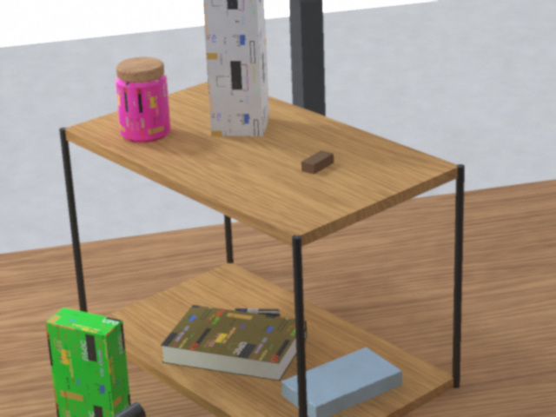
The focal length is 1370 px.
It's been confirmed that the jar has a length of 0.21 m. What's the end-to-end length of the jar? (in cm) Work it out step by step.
Actual span = 21.0 cm (your figure)
Answer: 21.0 cm
